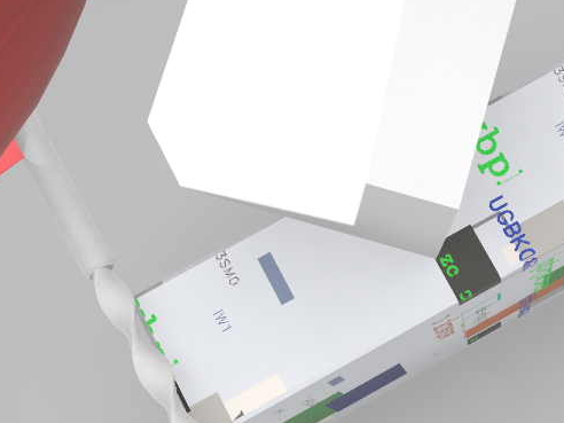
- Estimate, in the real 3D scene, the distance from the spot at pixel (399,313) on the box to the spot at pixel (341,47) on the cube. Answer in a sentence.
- From the spot at pixel (399,313) on the box to the spot at pixel (341,47) on the cube it is 54 mm.
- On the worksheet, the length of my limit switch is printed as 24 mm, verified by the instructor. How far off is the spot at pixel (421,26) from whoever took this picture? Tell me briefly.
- The depth of the spot at pixel (421,26) is 191 mm.
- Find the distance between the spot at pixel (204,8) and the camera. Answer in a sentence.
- The camera sees the spot at pixel (204,8) at a depth of 192 mm.
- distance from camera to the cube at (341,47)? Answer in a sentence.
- The camera is separated from the cube at (341,47) by 191 mm.
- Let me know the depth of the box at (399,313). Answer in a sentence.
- The camera sees the box at (399,313) at a depth of 227 mm.
